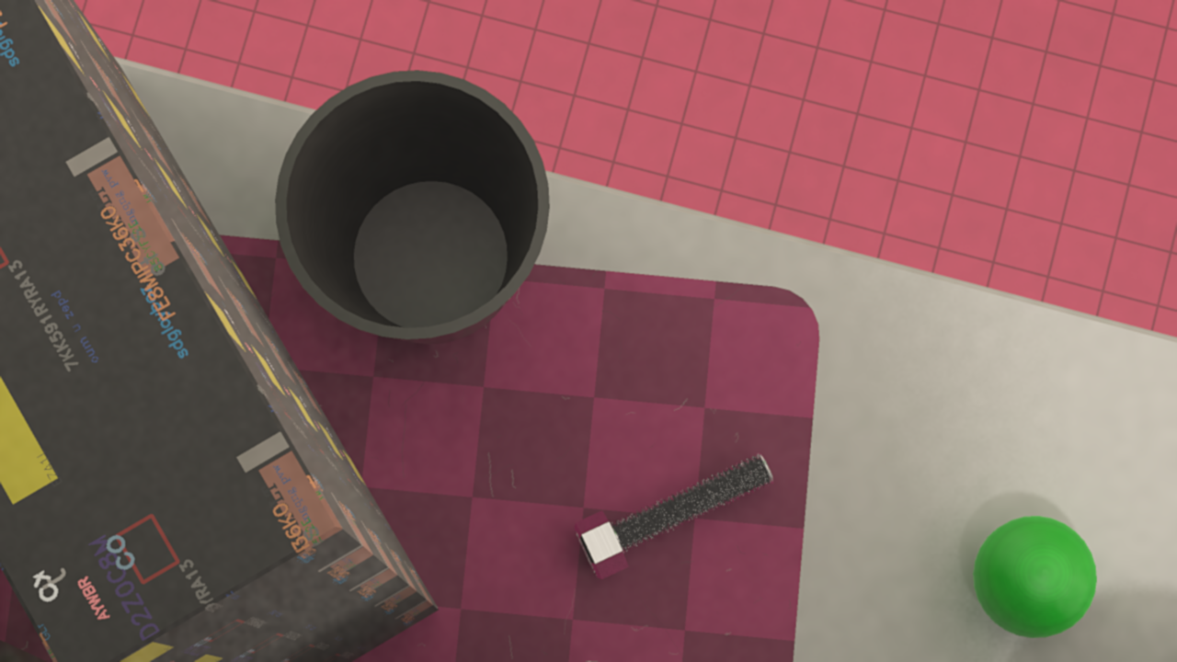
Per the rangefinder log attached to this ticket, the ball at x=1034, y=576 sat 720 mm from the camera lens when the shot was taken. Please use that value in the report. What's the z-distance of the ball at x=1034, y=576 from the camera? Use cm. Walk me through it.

Distance from the camera = 72.0 cm, as given
No estimate is needed, so the answer is 72.0 cm.
